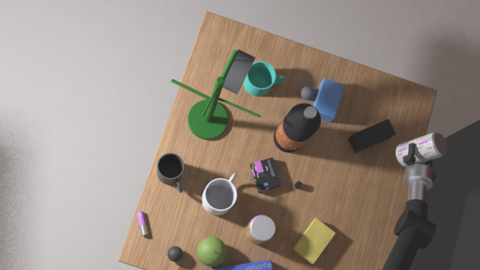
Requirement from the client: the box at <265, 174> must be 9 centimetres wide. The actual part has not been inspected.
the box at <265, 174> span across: 7 centimetres
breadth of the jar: 9 centimetres
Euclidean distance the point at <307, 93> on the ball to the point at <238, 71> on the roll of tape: 36 centimetres
